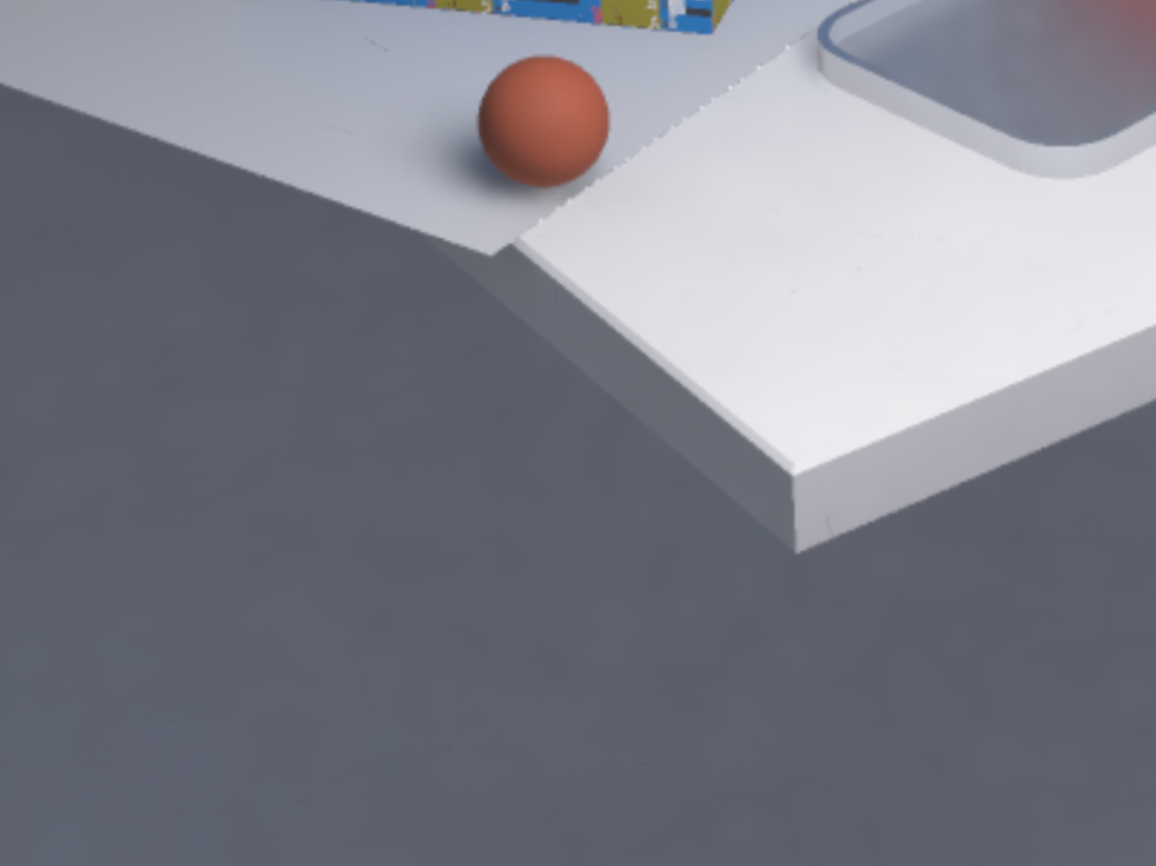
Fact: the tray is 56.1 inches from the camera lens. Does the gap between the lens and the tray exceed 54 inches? Yes.
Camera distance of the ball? 51.5 inches.
